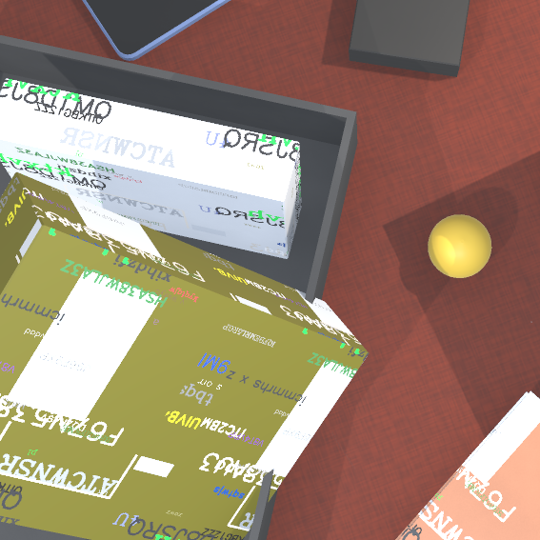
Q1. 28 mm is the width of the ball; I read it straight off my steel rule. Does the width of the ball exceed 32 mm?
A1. No

